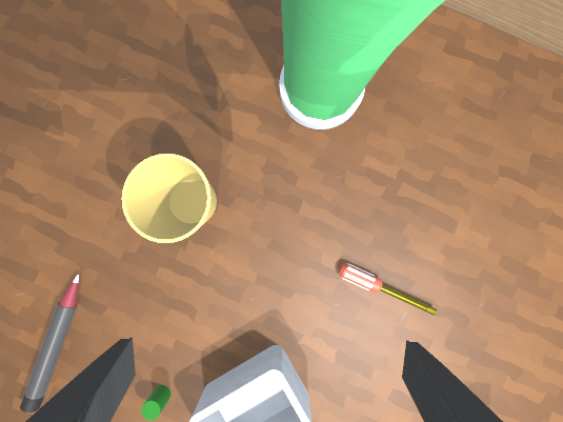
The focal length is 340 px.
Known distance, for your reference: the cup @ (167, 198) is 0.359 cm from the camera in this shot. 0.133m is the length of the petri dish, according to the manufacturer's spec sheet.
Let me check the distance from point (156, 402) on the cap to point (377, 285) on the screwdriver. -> 0.245m
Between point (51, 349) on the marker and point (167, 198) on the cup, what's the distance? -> 0.193m
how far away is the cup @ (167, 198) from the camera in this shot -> It looks closer to 0.359m, so I'd double-check that 0.359 cm.
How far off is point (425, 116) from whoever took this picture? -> 0.365m
